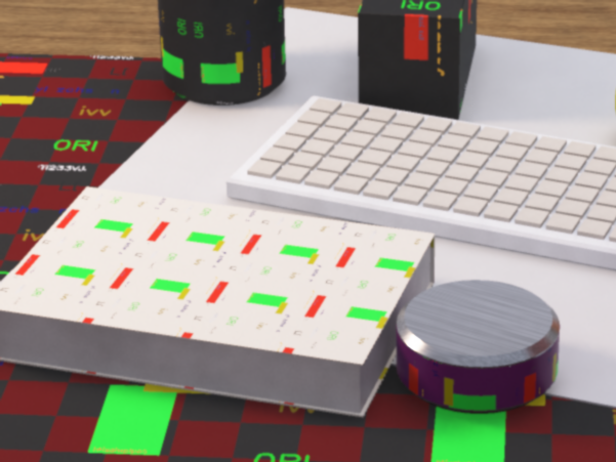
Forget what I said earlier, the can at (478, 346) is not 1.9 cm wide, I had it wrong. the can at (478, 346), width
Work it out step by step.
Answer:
Distance from the camera ≈ 107.8 cm
Opposite edges: (397, 346), (559, 346)
Size in pixels = 559 - 397 = 162 px
Focal length ≈ 2100 px
Real size = distance from the camera * size in pixels / focal length = 107.8 * 162 / 2100 = 8.3 cm
